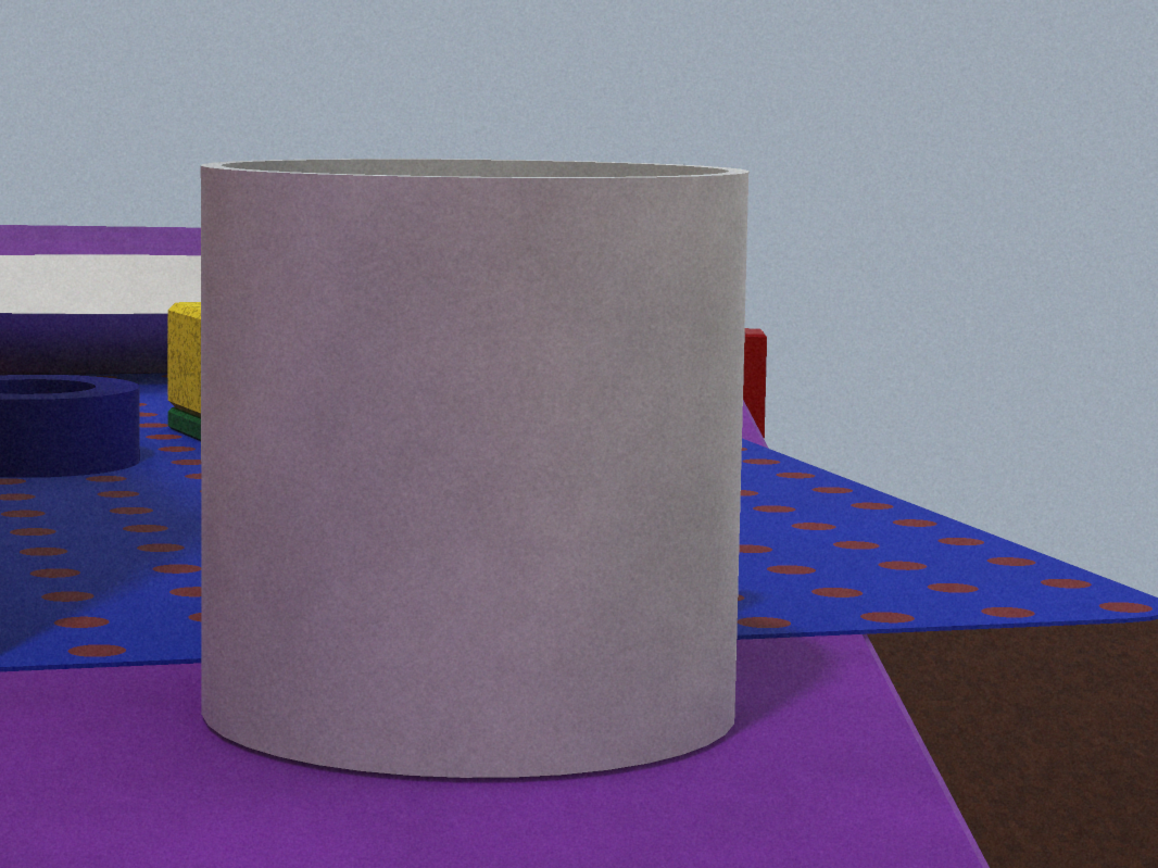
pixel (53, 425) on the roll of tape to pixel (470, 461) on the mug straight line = 292 mm
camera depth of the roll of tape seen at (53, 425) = 637 mm
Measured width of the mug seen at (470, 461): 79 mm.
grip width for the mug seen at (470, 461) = 79 mm
